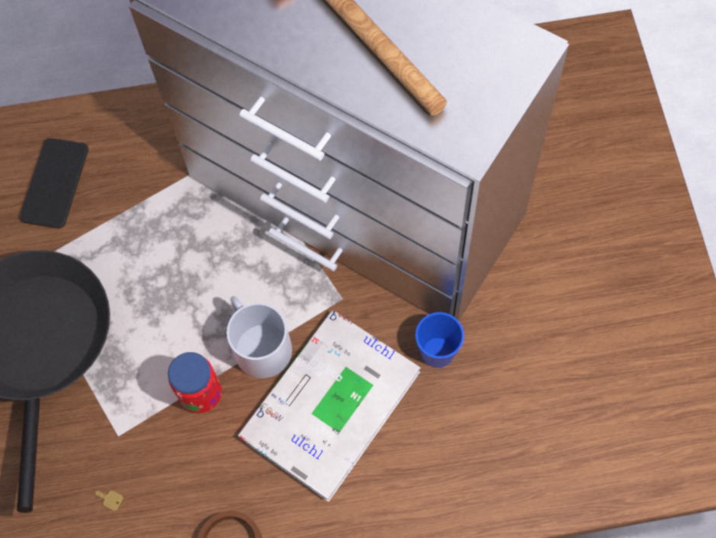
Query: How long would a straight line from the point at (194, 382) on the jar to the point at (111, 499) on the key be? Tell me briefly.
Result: Somewhere around 0.22 m.
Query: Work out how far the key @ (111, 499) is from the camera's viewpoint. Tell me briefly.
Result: Looks like 1.65 m.
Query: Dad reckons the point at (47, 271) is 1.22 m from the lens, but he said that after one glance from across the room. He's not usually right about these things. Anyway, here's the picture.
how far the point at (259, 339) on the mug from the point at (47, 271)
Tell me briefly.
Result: I'd say 0.35 m.
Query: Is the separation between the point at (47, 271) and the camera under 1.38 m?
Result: No
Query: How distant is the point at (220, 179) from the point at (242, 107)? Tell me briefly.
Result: Looks like 0.3 m.
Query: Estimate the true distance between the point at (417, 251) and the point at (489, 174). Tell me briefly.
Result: approx 0.25 m
